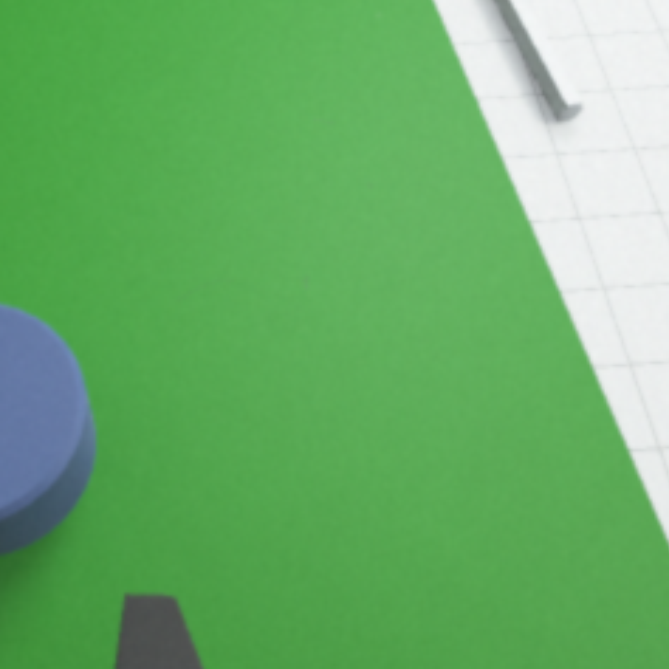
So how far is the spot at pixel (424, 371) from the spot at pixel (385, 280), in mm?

22 mm.

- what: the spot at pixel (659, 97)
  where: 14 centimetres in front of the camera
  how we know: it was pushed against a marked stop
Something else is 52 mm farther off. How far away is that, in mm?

192 mm.

